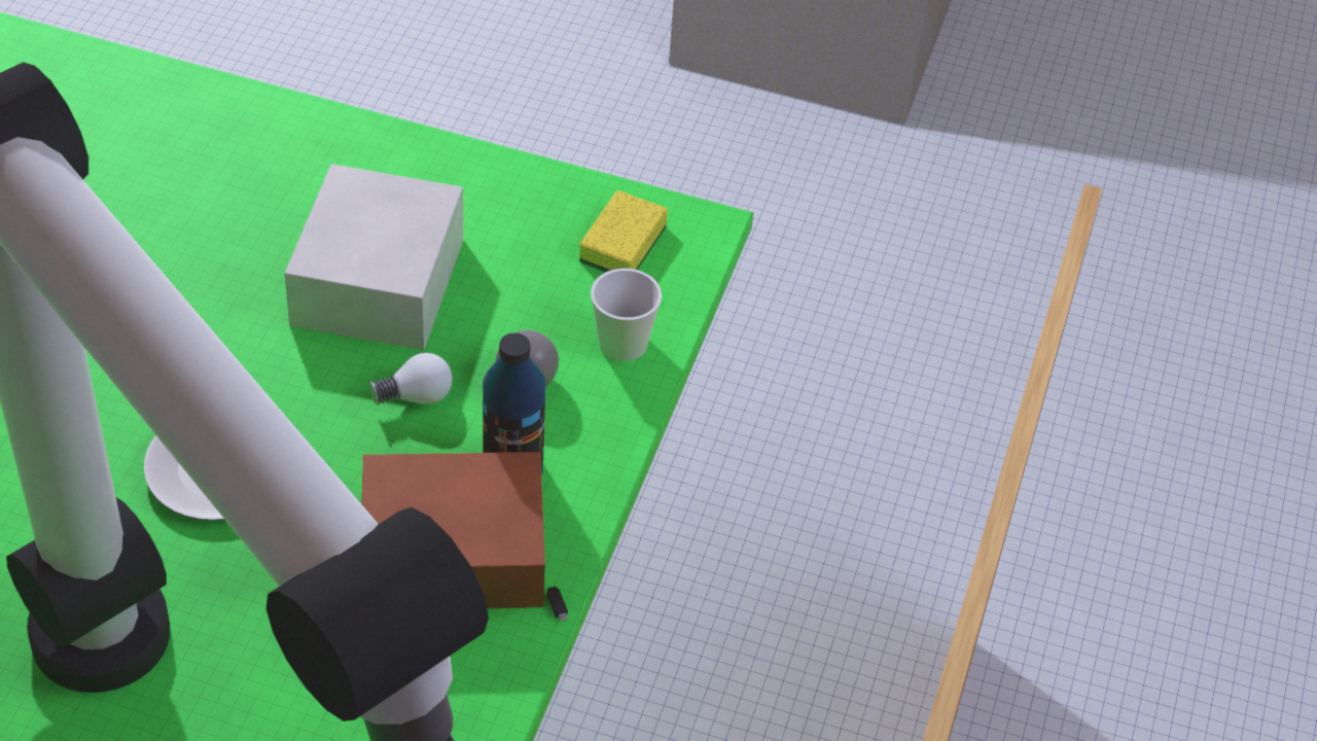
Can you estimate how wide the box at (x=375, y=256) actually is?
17 centimetres
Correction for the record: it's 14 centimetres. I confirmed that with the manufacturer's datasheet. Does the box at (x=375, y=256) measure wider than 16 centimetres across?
nope
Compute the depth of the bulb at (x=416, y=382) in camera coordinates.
195 centimetres
